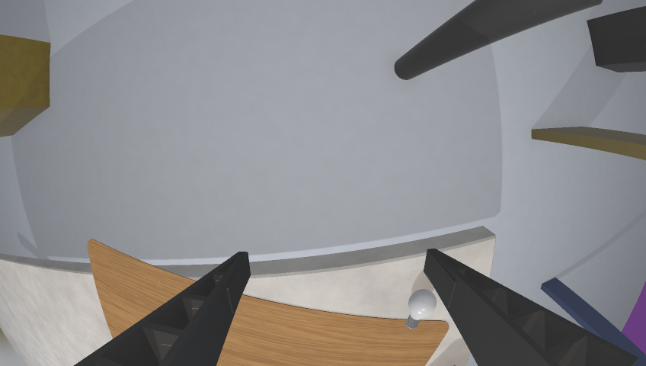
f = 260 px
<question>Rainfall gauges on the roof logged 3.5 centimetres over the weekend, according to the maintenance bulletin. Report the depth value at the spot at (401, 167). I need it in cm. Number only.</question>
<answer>96.6</answer>
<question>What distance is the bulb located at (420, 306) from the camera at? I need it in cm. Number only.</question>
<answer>19.1</answer>
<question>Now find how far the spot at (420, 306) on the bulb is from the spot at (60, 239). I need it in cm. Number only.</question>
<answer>204</answer>
